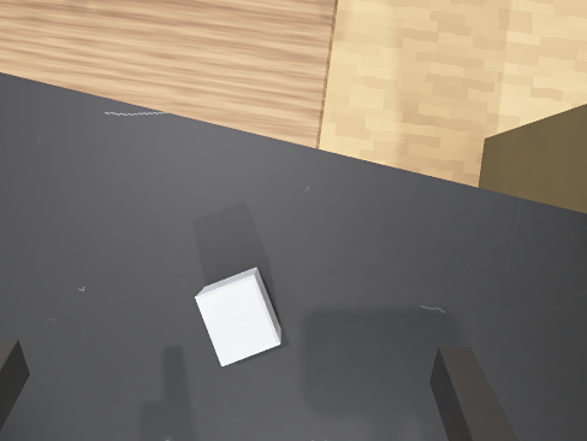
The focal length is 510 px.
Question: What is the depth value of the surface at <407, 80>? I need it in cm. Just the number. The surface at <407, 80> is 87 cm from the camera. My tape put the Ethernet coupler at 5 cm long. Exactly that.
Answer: 87

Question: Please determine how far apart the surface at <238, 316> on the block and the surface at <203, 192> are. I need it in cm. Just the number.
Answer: 7

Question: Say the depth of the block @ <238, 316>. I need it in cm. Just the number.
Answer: 24

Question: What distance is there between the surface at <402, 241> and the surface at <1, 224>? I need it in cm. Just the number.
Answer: 21

